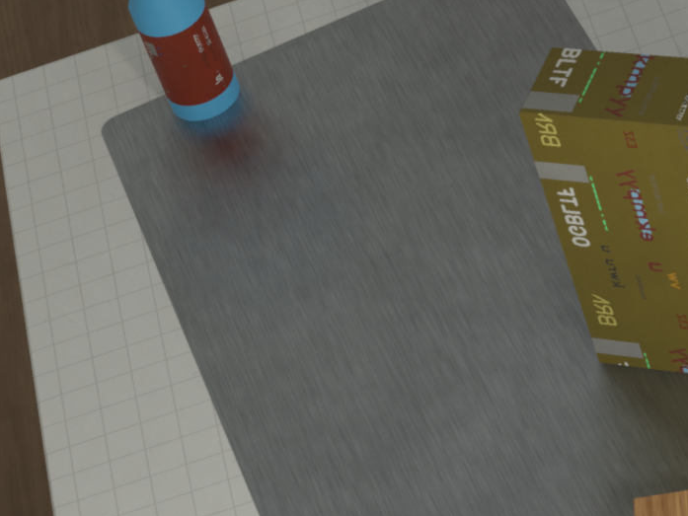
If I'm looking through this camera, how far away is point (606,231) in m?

1.8 metres

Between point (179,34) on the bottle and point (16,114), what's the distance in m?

0.18 metres

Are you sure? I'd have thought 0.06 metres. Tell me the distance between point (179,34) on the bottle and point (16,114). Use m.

0.18 metres

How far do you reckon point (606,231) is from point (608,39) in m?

0.34 metres

